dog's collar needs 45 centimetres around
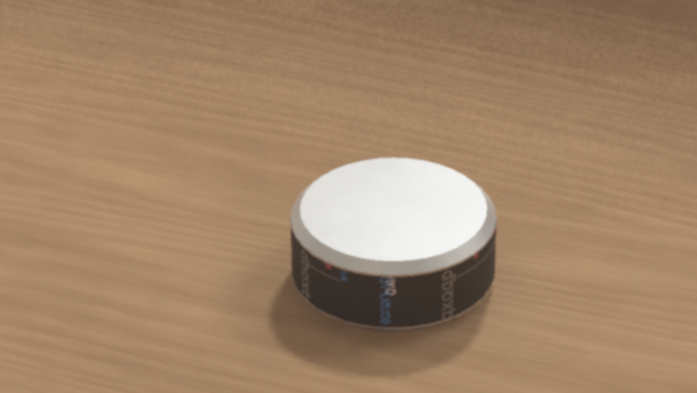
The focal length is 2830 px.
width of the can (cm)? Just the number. 8.4
